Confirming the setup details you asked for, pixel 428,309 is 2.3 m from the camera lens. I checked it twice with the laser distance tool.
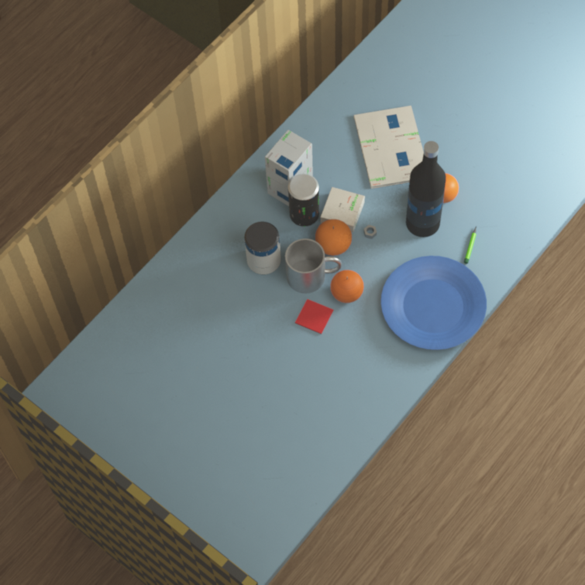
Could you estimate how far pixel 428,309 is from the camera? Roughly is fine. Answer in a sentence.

The camera is 2.3 m from pixel 428,309.

